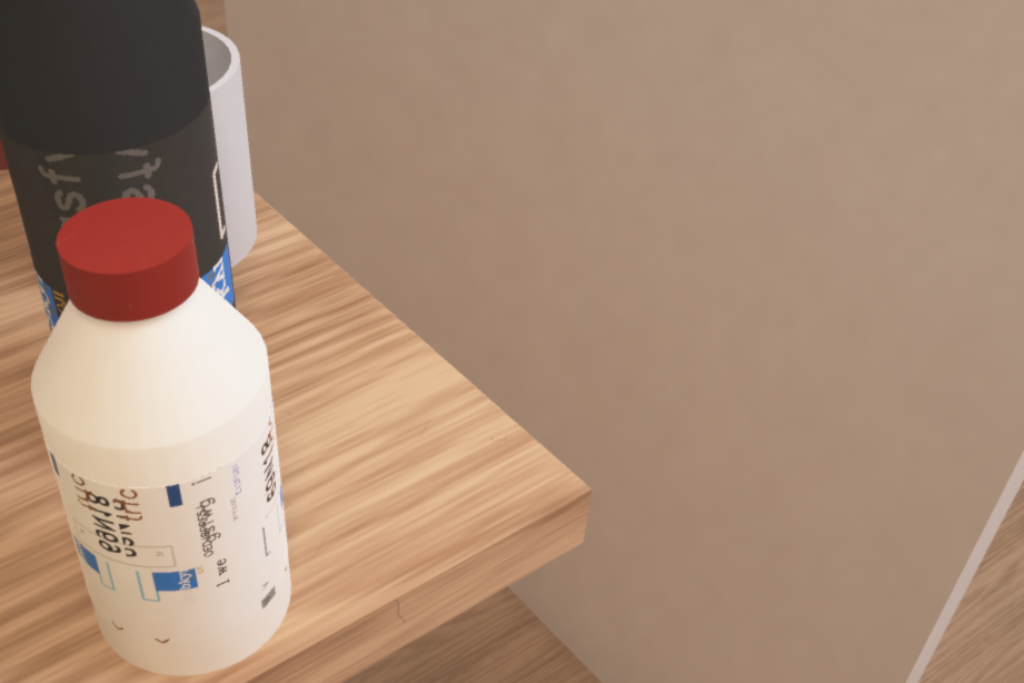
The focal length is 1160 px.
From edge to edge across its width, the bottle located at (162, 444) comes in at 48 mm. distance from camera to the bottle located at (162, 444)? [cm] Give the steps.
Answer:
Real size = 4.8 cm (given)
Edge pixels: (52, 465), (272, 404)
Size in the image = sqrt((272 - 52)^2 + (465 - 404)^2) = 228 px
Depth = focal length * real size / size in the image = 1160 * 4.8 / 228 = 24.4 cm
